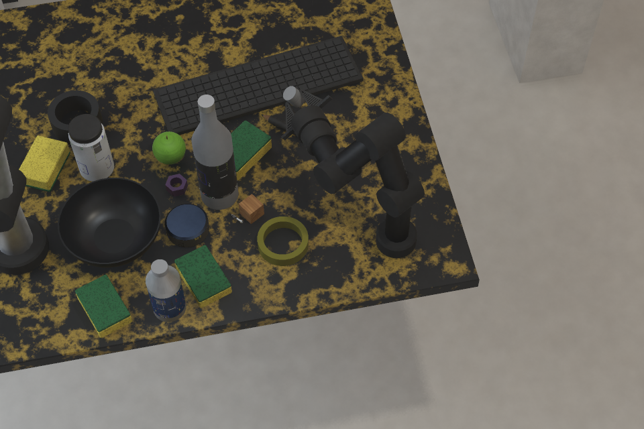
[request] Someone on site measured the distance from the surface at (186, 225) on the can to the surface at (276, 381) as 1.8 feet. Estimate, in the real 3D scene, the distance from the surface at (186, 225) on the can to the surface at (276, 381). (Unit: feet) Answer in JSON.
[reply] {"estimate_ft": 1.8}
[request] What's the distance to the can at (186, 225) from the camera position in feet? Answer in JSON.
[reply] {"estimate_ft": 5.6}
